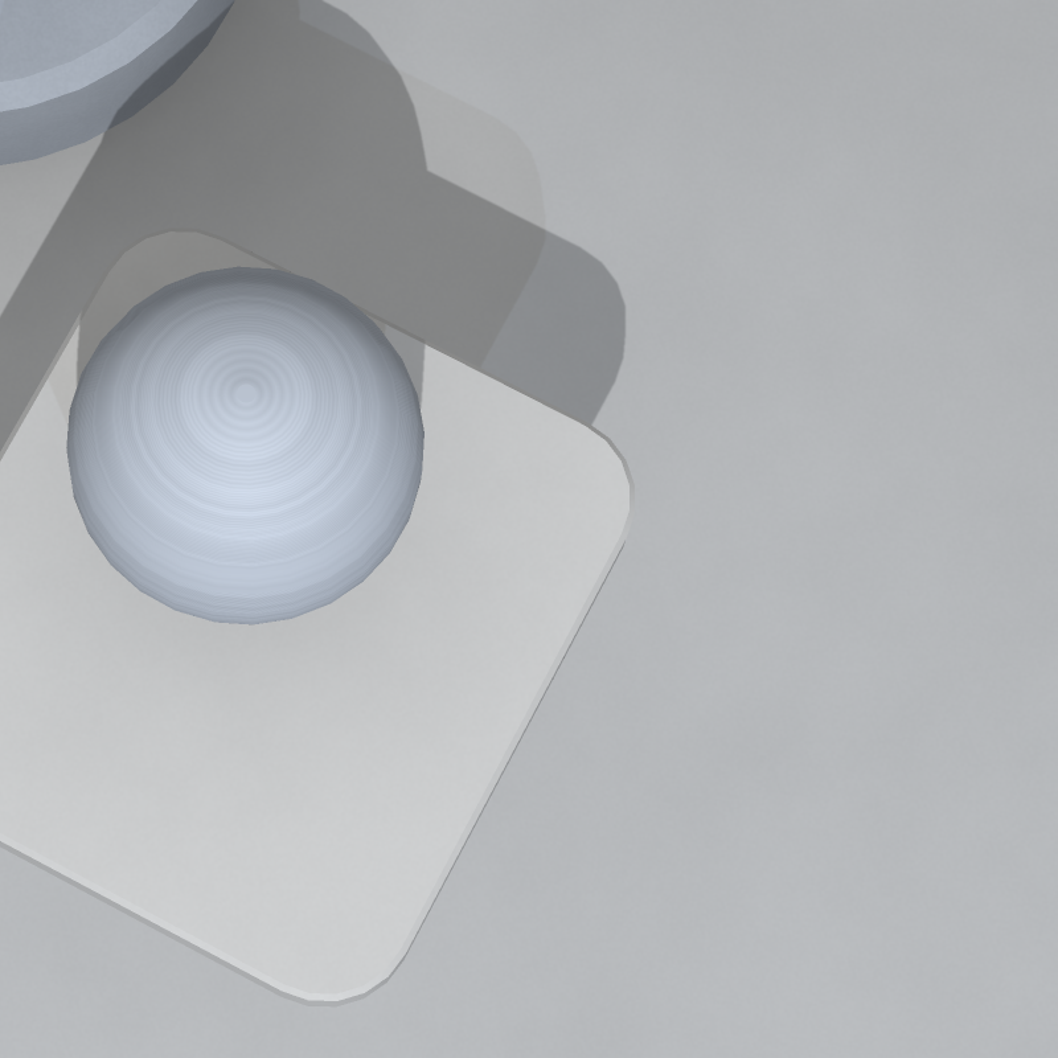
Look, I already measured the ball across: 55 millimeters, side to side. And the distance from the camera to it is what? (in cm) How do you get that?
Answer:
Real size: about 5.5 cm, as given
Opposite edges: (71, 472), (421, 418)
Size in pixels = sqrt((421 - 71)^2 + (472 - 418)^2) = 354 px
Focal length: about 4220 px
Distance from the camera = focal length * real size / size in pixels = 4220 * 5.5 / 354 = 65.6 cm
